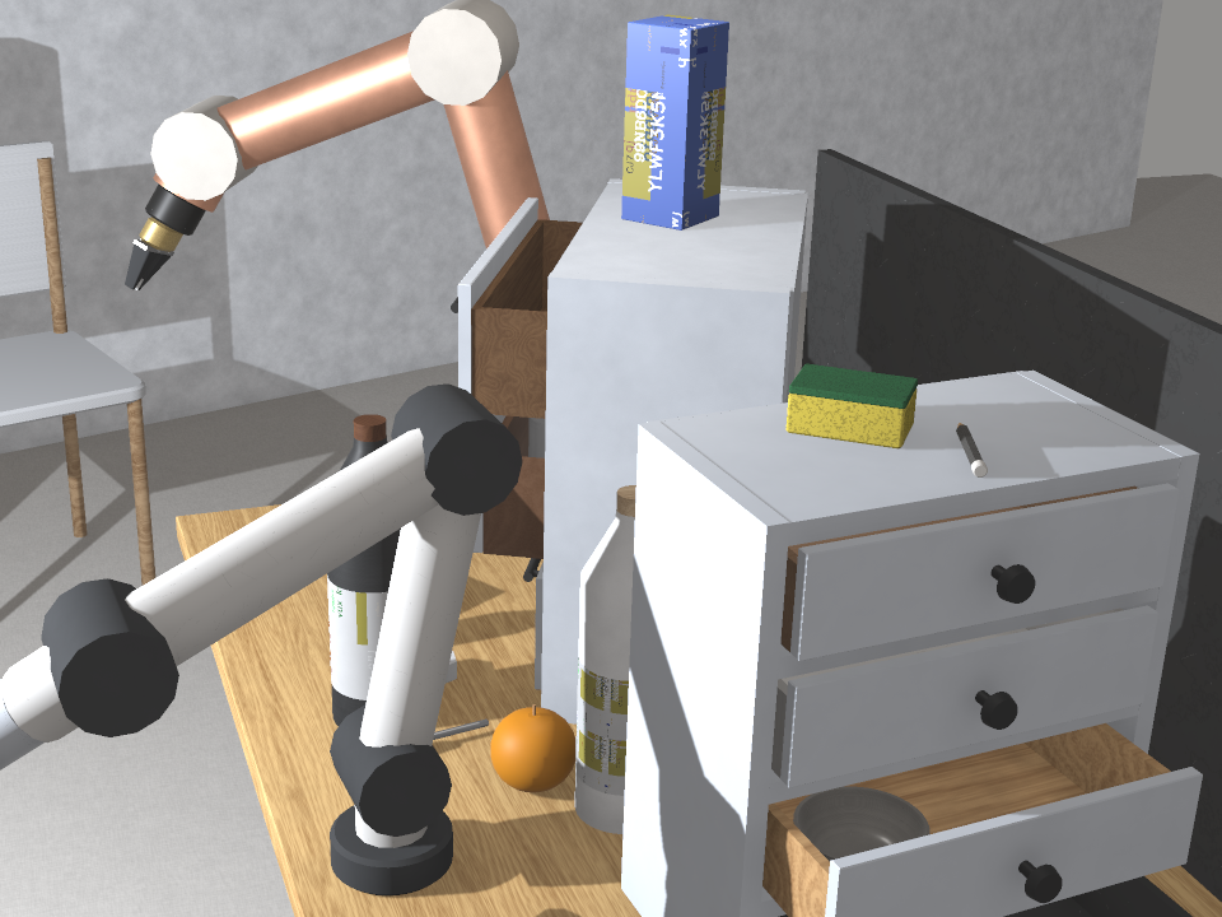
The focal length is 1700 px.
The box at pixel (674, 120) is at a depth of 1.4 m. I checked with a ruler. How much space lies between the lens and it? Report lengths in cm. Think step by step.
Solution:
Distance = 140.0 cm (as stated)
No estimate is needed, so the answer is 140.0 cm.
